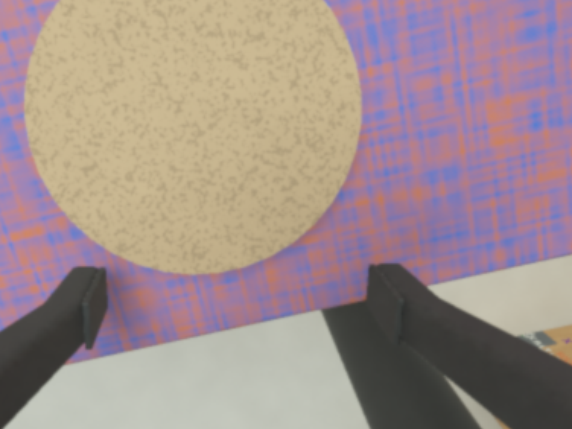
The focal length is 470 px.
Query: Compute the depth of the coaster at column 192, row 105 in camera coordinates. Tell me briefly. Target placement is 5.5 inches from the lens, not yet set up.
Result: 5.1 inches or so.
